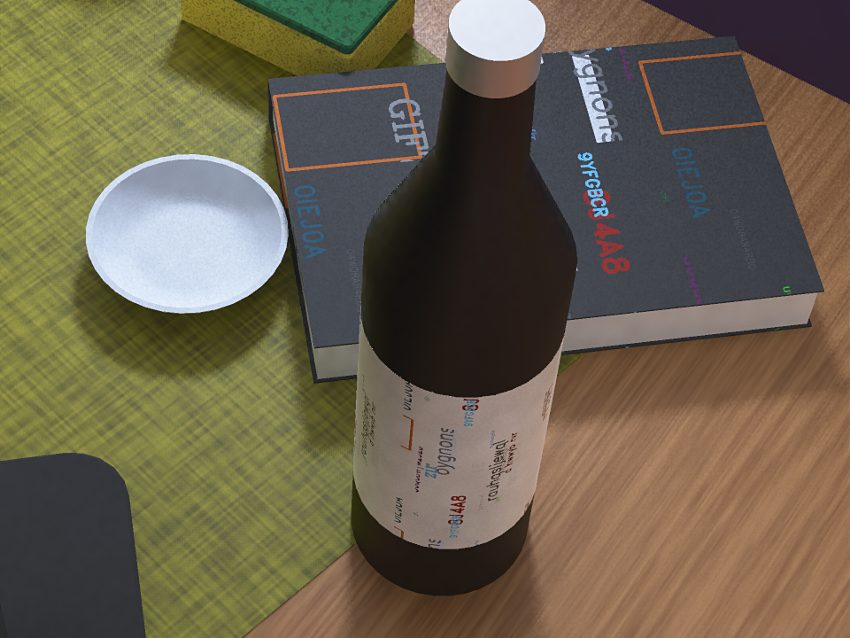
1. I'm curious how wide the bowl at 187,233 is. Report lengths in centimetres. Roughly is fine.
9
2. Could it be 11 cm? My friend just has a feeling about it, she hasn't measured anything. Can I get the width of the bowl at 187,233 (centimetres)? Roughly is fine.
9
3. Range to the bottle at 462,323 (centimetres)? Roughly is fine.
70
